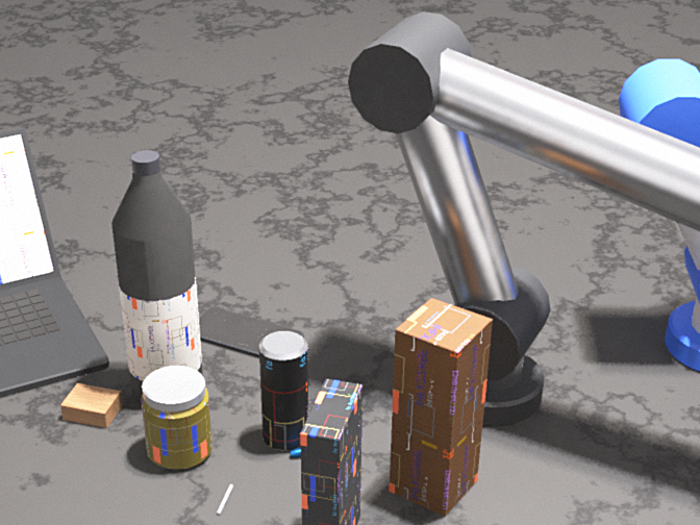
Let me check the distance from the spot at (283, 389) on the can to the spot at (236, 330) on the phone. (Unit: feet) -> 0.8
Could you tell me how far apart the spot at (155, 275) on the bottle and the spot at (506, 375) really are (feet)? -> 1.3
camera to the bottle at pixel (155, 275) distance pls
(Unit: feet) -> 4.3
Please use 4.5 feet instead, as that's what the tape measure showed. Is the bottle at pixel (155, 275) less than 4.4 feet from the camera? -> no
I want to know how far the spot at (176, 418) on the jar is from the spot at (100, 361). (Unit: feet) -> 0.8
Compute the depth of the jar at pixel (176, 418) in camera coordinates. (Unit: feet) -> 4.4
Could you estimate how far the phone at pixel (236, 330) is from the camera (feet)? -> 5.3
